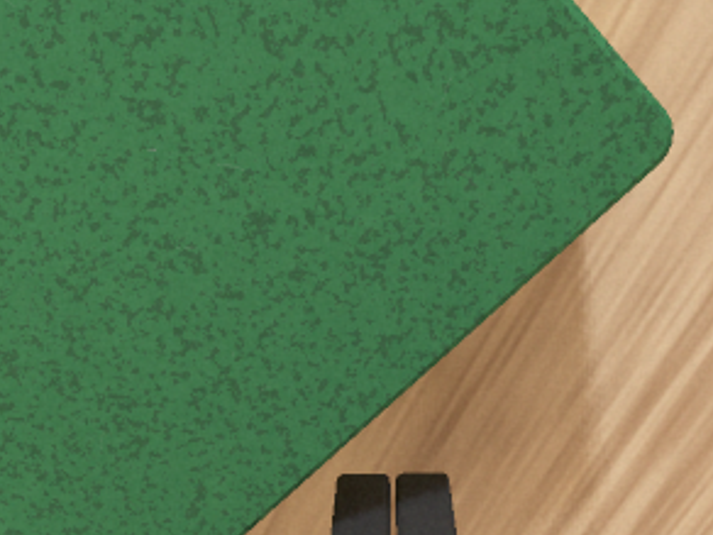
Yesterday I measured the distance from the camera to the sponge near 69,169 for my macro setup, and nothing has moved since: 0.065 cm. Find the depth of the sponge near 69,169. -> Roughly 0.065 metres. The 0.065 cm figure must have the wrong number or unit.
